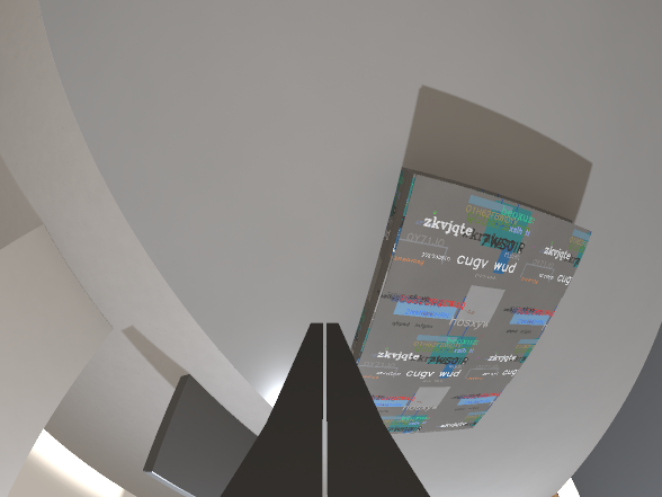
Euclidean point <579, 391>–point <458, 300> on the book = 36 cm.
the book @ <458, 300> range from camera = 17 cm.
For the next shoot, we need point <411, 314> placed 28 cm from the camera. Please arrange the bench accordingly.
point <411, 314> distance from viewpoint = 17 cm.
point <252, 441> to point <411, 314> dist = 175 cm.
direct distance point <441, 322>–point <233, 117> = 18 cm.
